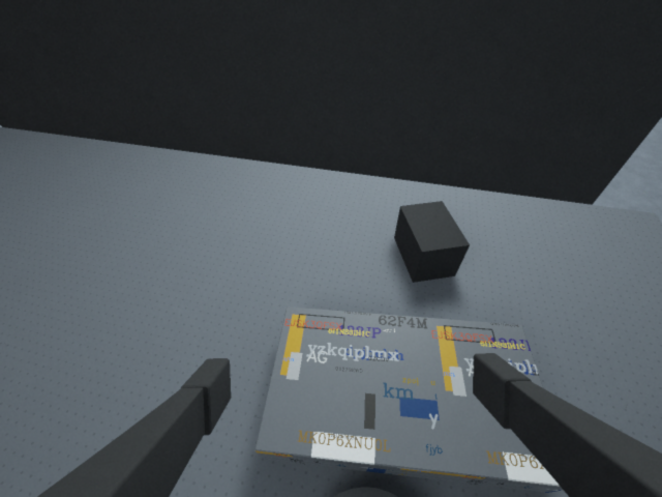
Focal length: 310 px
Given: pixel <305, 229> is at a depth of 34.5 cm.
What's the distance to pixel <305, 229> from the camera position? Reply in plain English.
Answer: That's given as 34.5 cm.
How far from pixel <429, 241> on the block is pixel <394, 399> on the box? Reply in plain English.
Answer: Straight line: 13.3 cm.
